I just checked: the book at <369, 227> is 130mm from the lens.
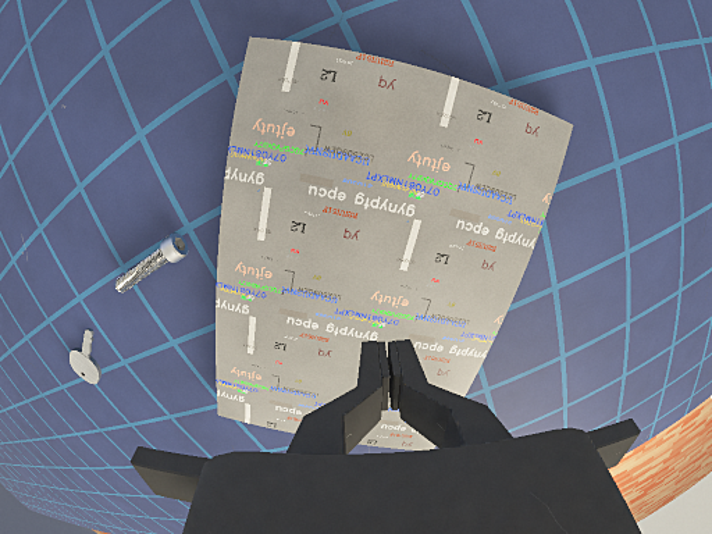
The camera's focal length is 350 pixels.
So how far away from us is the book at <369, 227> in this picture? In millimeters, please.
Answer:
130mm
